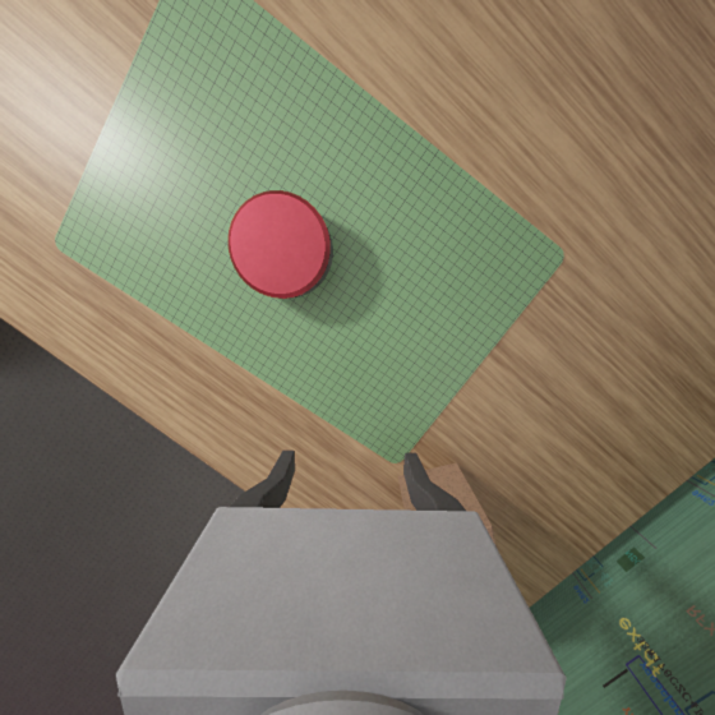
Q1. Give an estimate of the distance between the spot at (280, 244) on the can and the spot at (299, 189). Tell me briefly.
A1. Roughly 0.063 metres in a straight line.

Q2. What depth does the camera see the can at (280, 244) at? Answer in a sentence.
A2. I'd estimate 0.242 metres.

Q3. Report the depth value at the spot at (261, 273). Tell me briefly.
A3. Looks like 0.247 metres.

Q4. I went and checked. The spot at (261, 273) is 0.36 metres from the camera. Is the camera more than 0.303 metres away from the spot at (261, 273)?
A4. Yes

